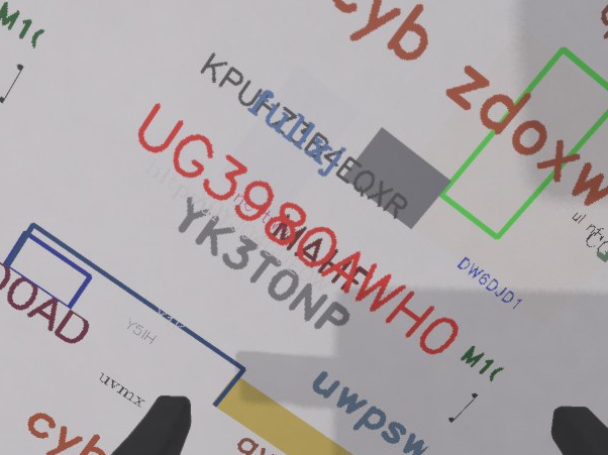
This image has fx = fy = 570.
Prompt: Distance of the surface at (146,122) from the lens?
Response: 11.6 centimetres.

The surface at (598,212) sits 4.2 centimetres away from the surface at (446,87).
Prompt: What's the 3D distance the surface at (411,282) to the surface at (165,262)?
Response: 5.5 centimetres.

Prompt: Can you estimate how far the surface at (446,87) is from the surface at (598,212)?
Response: 4.2 centimetres.

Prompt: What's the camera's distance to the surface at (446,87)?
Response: 11.5 centimetres.

